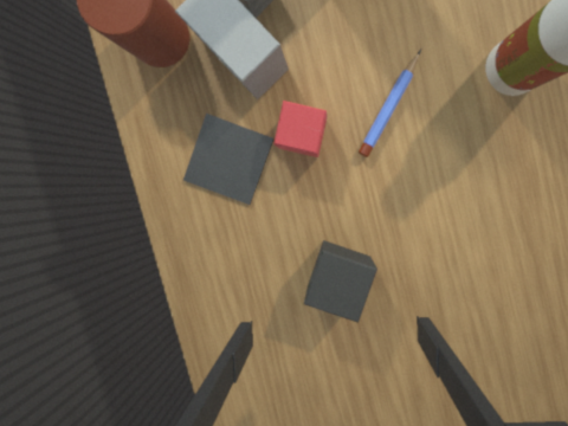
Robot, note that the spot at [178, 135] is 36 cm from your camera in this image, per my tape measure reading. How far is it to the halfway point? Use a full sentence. That would be 18 cm.
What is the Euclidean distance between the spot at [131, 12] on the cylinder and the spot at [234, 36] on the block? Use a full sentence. From the spot at [131, 12] on the cylinder to the spot at [234, 36] on the block it is 8.5 cm.
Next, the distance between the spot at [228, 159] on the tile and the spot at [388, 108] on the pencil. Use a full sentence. The spot at [228, 159] on the tile and the spot at [388, 108] on the pencil are 17.9 cm apart.
